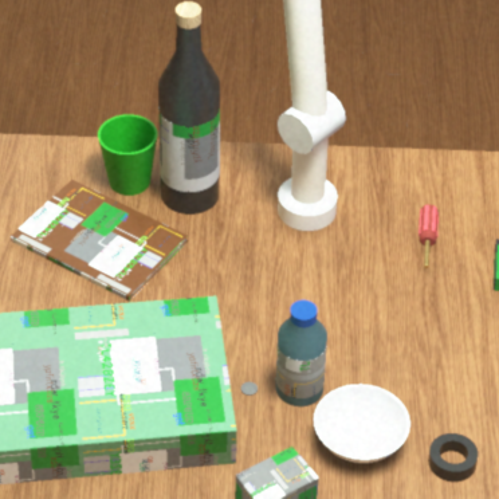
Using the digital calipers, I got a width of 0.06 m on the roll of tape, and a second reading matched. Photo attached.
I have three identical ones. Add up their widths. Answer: That comes to 0.18 m.
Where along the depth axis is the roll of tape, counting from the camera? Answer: The camera is 2.35 m from the roll of tape.
